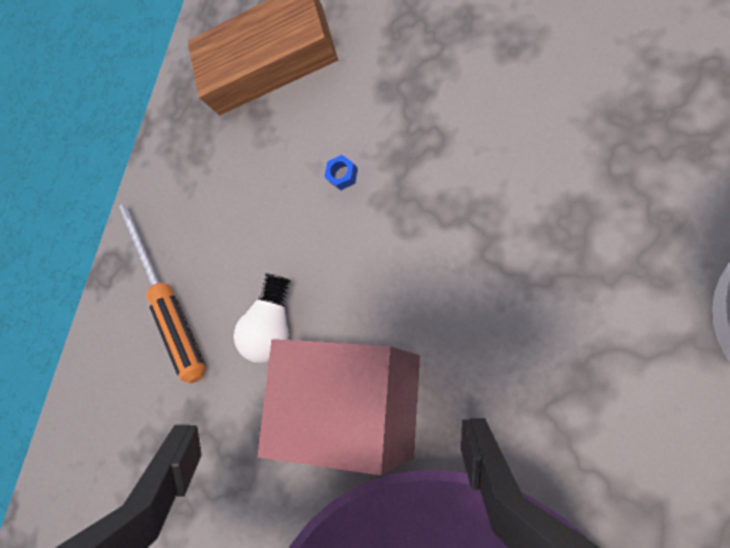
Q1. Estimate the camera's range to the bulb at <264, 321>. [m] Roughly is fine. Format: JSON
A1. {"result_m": 0.21}

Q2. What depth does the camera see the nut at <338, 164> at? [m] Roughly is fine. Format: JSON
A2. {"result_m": 0.24}

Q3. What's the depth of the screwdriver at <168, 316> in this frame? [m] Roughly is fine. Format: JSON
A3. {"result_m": 0.24}

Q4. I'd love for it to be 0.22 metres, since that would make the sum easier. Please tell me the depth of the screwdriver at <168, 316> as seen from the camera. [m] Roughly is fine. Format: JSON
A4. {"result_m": 0.24}

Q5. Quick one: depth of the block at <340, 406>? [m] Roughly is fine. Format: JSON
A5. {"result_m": 0.17}

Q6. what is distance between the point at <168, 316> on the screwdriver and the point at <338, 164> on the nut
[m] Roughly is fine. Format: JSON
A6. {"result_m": 0.1}

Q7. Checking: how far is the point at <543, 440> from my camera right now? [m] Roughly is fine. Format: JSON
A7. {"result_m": 0.19}

